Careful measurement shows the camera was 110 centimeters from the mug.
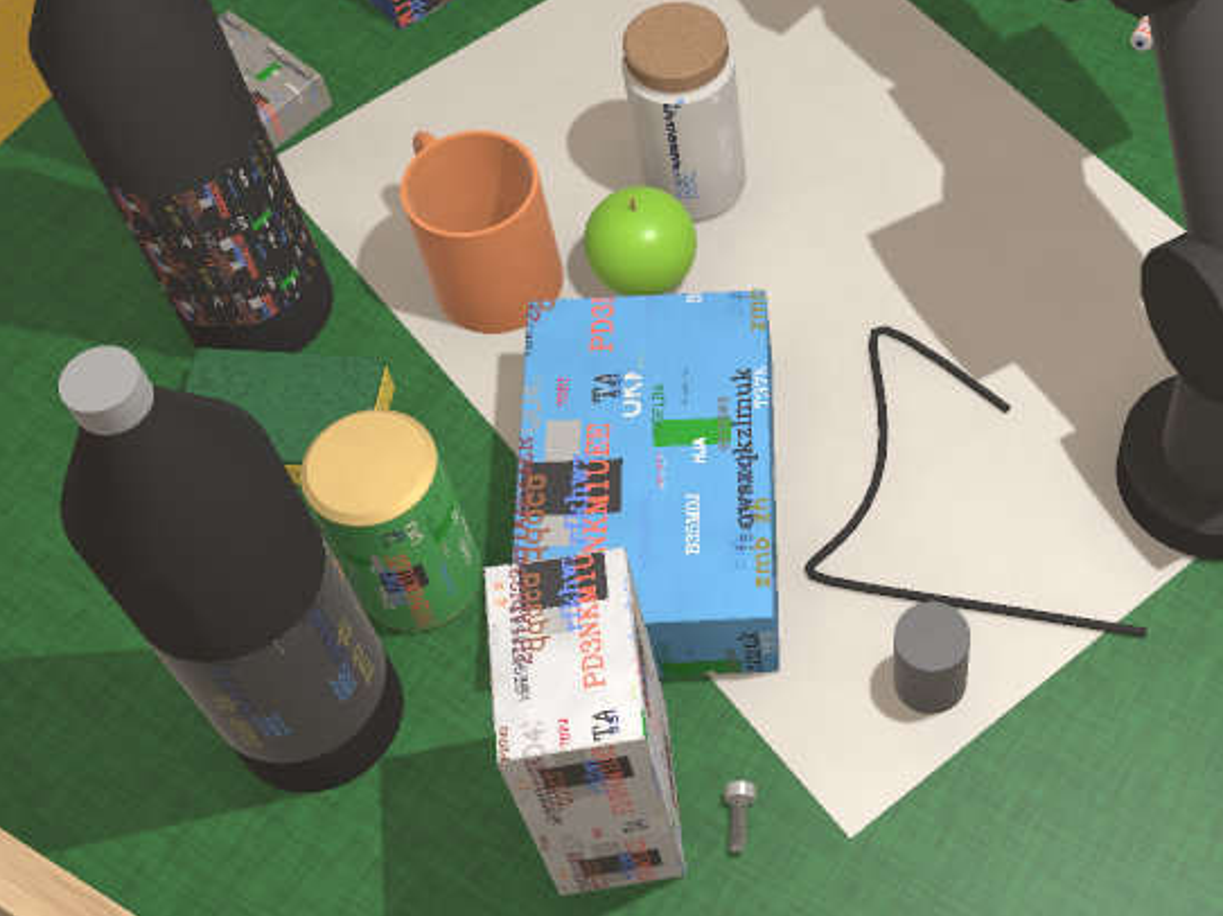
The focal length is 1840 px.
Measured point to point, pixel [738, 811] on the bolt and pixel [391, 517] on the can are 23 centimeters apart.
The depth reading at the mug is 110 centimeters.
